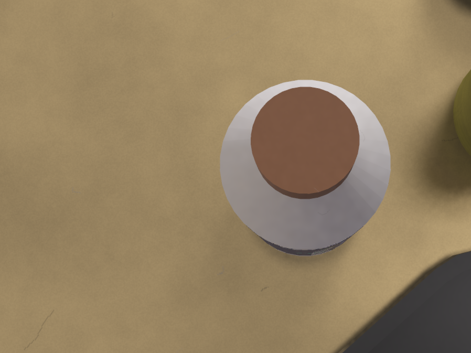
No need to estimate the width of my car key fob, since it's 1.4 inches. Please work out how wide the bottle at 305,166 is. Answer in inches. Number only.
2.2
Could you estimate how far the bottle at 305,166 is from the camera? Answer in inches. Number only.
7.3
